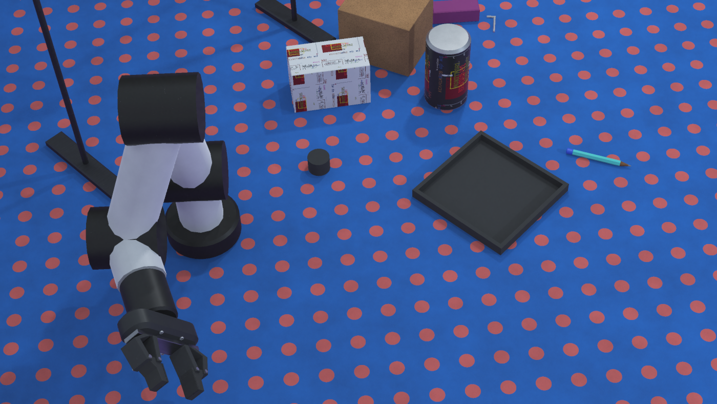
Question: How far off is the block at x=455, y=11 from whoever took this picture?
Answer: approximately 1.85 metres

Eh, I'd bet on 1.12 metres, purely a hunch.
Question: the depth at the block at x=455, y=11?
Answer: approximately 1.85 metres

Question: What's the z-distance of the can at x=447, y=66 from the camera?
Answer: approximately 1.67 metres

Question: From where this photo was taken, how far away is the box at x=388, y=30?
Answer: approximately 1.74 metres

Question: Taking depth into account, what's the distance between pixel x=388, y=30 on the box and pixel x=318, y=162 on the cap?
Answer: approximately 0.24 metres

